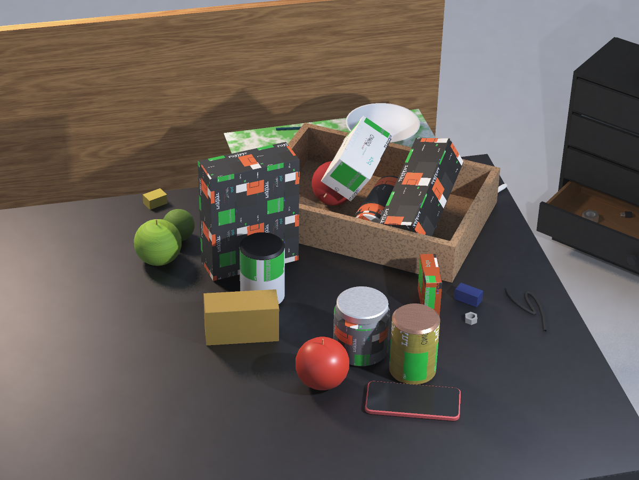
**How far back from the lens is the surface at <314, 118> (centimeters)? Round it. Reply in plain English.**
I'd estimate 326 centimeters.

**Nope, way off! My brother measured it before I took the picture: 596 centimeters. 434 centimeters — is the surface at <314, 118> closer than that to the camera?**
Nope

